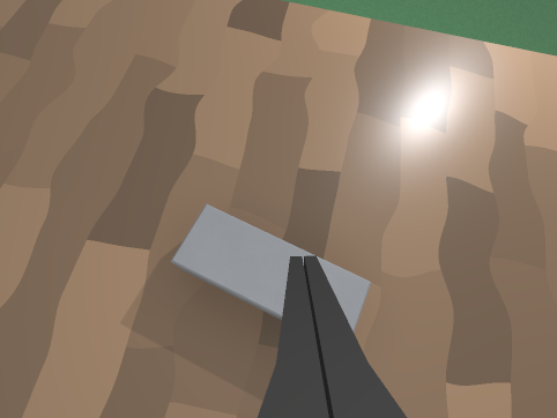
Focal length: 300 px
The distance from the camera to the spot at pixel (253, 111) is 247 mm.
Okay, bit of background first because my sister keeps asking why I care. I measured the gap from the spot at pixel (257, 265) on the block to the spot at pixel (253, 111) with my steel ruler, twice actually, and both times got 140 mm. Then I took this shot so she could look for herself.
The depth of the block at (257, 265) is 181 mm.
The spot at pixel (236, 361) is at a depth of 185 mm.
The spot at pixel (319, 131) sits 253 mm from the camera.
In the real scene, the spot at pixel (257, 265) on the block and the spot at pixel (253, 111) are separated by 140 mm, point to point.
